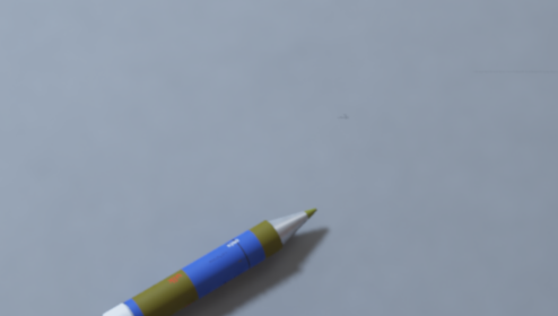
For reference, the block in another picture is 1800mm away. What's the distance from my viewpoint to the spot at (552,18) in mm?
About 505mm from the camera.
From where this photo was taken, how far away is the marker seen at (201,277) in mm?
The marker seen at (201,277) sits about 396mm away.
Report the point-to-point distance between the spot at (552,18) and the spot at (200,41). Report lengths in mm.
About 186mm apart.
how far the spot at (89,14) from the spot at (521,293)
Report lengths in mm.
Estimated: 258mm.
